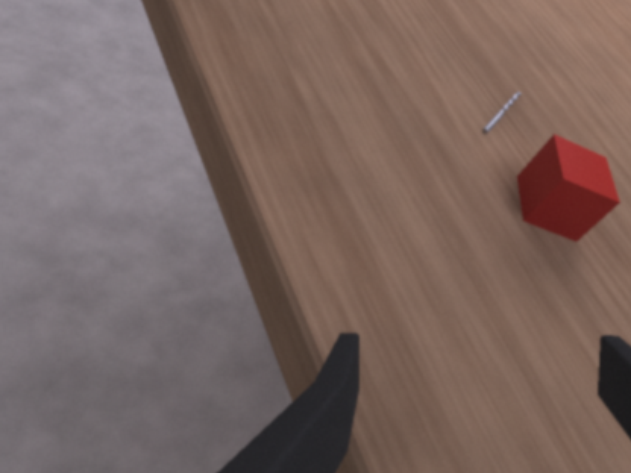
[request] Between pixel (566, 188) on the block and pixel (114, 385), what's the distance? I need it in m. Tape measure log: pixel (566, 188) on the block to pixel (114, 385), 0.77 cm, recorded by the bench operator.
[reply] I think there's been a mix-up: it looks like 0.767 meters, not 0.77 cm.
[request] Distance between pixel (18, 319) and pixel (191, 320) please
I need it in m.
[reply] Straight line: 0.229 meters.
